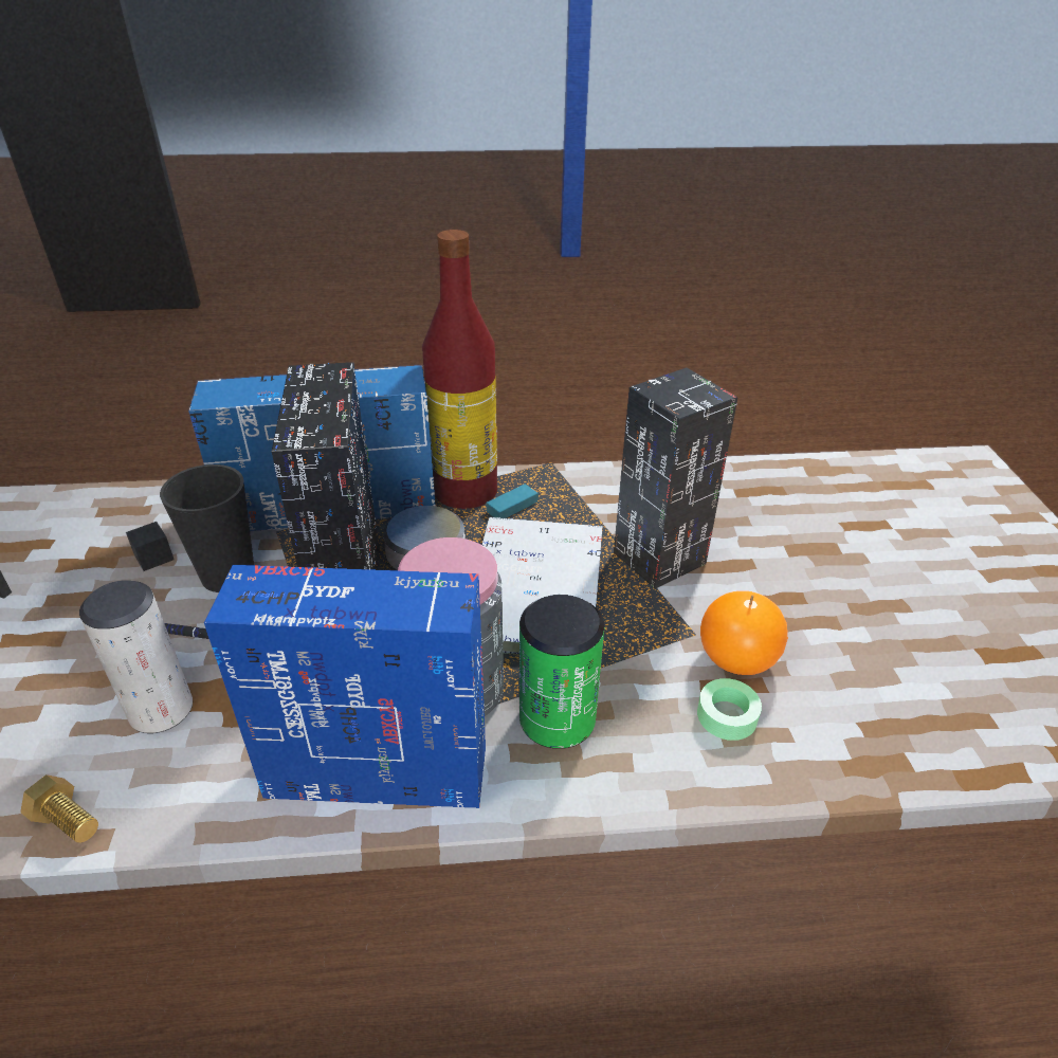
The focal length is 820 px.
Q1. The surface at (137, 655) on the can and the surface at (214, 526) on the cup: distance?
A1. ~0.168 meters

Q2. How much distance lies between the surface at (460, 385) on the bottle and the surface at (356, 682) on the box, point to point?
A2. ~0.387 meters

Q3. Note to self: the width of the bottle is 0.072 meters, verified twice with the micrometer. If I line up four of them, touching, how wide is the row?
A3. 0.288 meters

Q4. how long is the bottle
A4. ~0.303 meters

